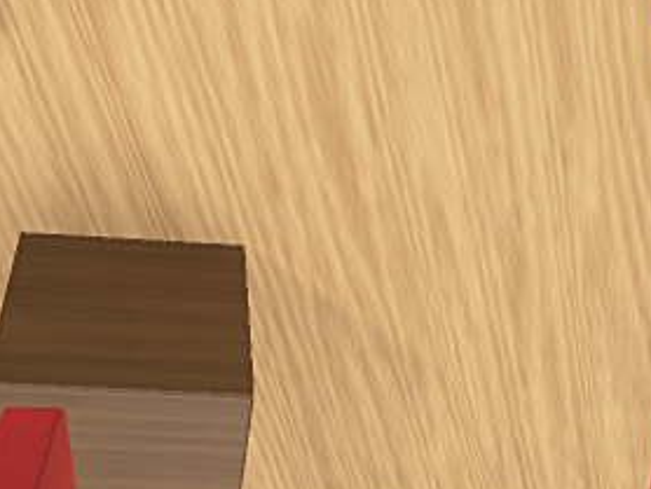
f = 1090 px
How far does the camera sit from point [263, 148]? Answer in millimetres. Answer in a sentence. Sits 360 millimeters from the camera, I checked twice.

It's 360 millimeters.

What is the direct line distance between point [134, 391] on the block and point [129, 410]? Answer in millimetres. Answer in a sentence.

It comes to 7 millimeters.

